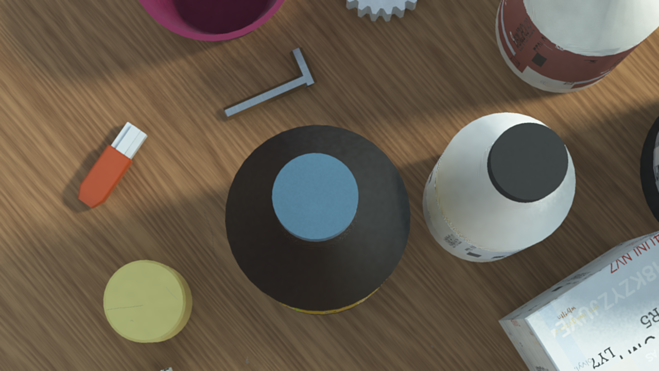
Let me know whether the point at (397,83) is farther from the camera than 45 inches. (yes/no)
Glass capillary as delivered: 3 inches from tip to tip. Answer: no
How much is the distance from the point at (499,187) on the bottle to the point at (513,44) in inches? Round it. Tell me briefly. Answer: Close to 8 inches.
